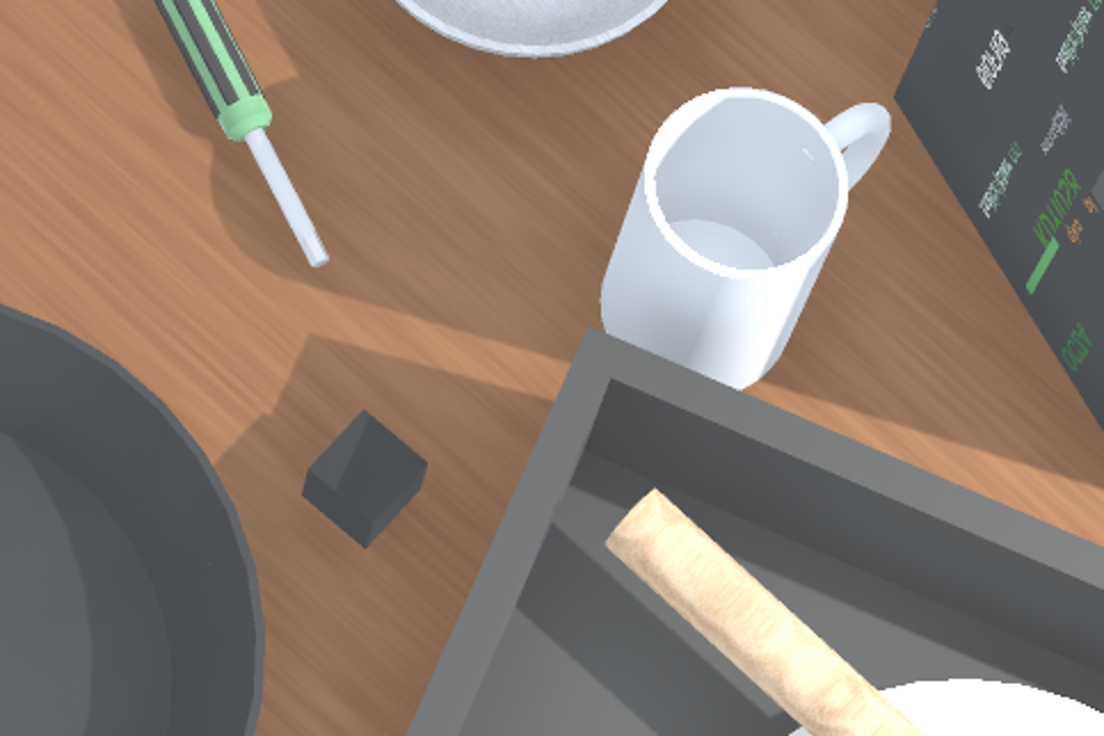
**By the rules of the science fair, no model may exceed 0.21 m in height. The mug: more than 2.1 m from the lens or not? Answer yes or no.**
no

